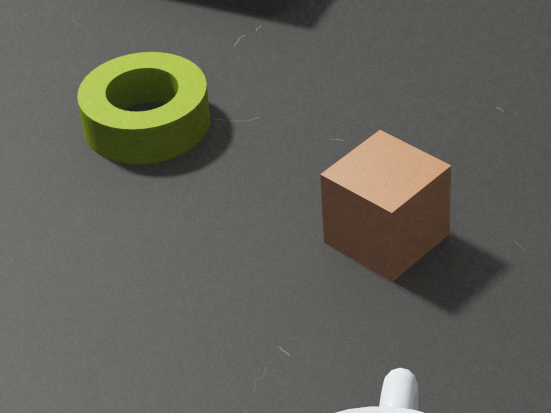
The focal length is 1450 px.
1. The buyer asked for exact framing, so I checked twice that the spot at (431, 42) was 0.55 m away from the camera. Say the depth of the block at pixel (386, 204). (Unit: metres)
~0.438 m.
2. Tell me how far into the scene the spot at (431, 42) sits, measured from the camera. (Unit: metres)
0.55 m.
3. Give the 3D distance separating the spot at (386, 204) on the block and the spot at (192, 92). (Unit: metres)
~0.103 m.
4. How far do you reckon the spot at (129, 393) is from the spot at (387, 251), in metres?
~0.09 m.
